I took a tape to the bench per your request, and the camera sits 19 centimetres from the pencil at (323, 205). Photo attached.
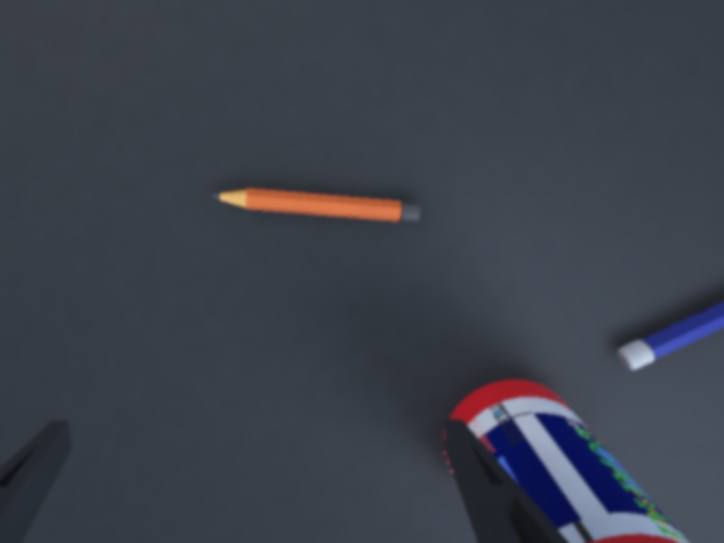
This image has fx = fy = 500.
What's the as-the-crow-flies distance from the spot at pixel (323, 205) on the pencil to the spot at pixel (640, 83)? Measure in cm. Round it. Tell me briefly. 13 centimetres
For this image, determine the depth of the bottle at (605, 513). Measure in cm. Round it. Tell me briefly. 17 centimetres.
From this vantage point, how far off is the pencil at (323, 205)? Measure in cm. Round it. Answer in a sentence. The answer is 19 centimetres.
